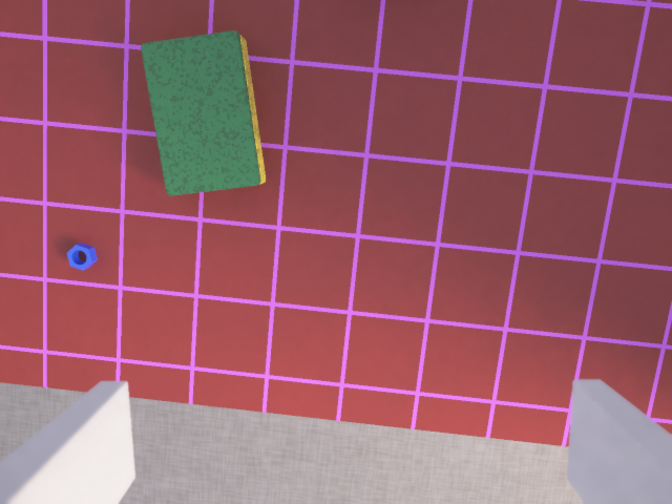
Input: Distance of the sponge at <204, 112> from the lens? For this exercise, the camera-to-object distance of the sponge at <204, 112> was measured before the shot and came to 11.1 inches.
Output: The range from the camera to the sponge at <204, 112> is 11.1 inches.
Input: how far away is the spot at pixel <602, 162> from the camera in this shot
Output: In camera coordinates, the spot at pixel <602, 162> has a depth of 11.7 inches.
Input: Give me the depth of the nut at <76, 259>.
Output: Along the camera's viewing axis, the nut at <76, 259> is 12.5 inches out.
